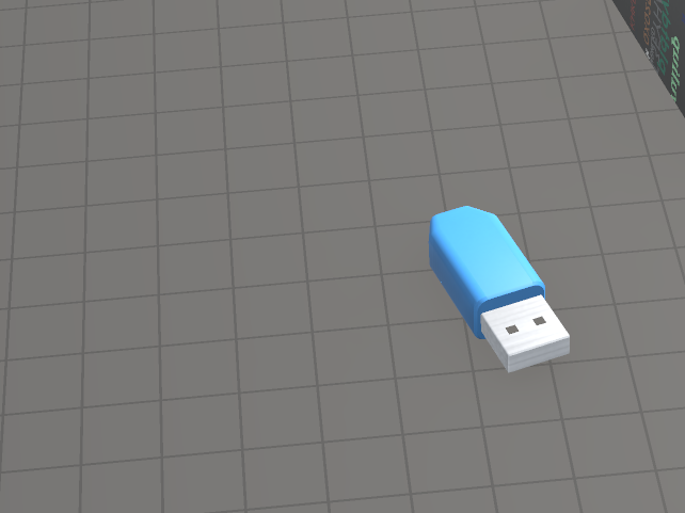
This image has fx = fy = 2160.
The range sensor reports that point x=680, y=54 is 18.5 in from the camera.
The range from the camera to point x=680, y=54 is 18.5 in.
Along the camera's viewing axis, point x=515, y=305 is 16.6 in out.
